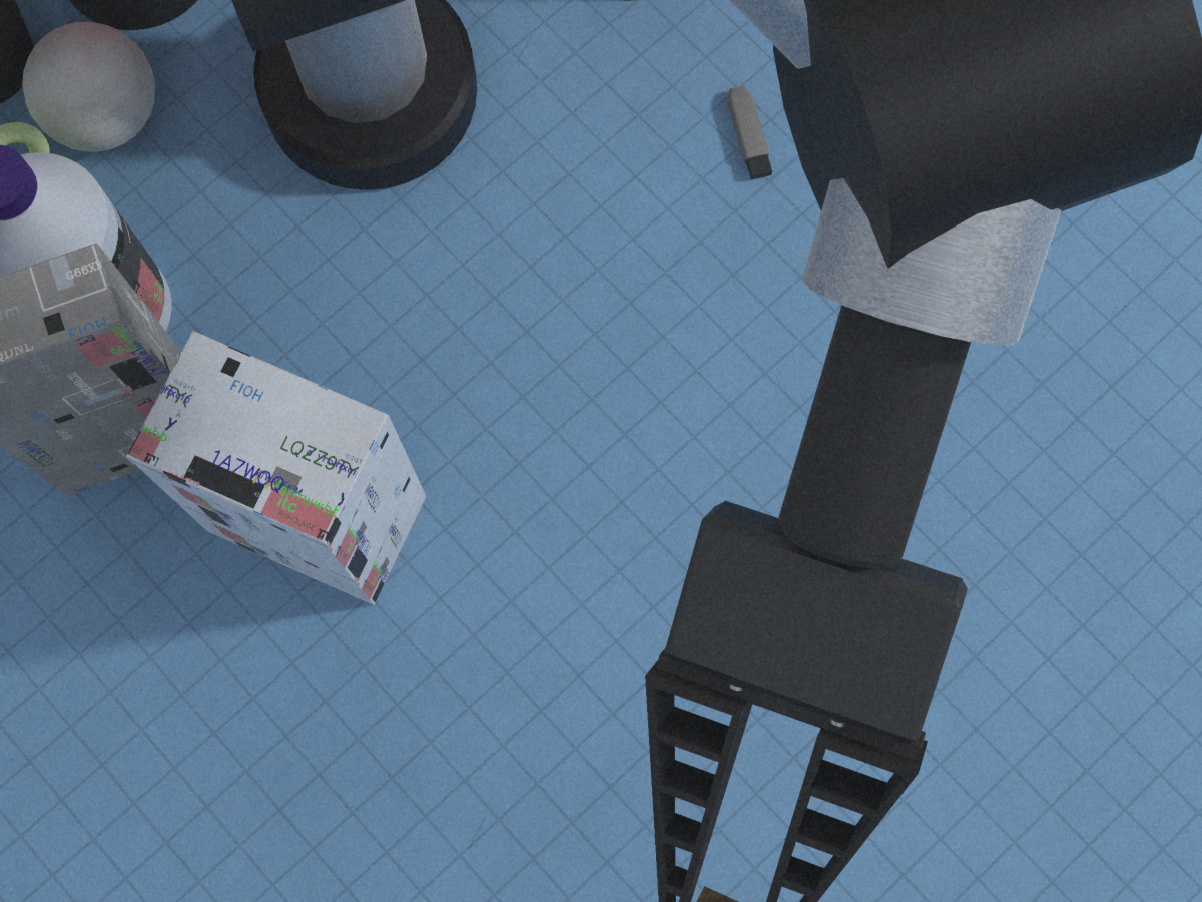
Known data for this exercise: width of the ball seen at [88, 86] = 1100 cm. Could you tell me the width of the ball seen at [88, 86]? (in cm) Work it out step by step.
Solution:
1100 cm can't be right, so I'll go by the picture.
Distance from the camera ≈ 90.8 cm
Edge pixels: (29, 56), (149, 116)
Span in pixels = √((149 - 29)² + (116 - 56)²) = 134 px
Focal length ≈ 1760 px
Real span = distance from the camera · span in pixels / focal length = 90.8 · 134 / 1760 = 6.9 cm
